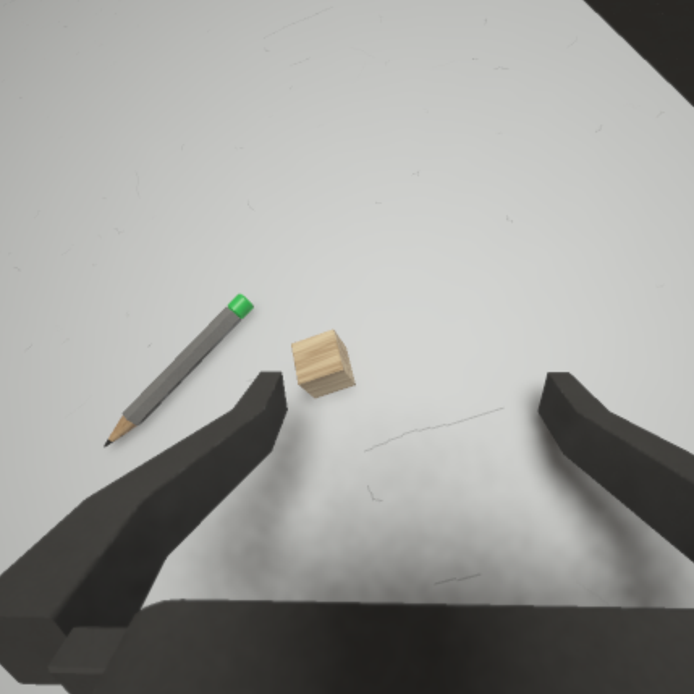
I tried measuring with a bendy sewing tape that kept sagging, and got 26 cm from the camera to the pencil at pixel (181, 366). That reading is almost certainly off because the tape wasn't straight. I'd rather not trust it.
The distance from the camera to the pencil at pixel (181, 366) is 18.1 cm.
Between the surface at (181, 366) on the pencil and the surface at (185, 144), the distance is 17.5 cm.
